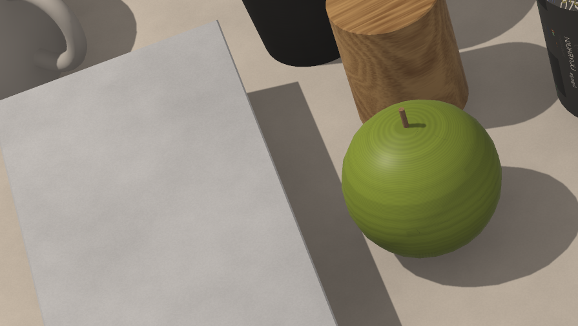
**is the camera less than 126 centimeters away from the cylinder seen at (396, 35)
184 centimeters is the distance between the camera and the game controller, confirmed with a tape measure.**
yes

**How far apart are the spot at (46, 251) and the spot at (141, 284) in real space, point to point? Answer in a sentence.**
The segment joining the spot at (46, 251) and the spot at (141, 284) has a length of 5 centimeters.

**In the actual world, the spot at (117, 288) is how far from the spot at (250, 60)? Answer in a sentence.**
The 3D distance between the spot at (117, 288) and the spot at (250, 60) comes to 20 centimeters.

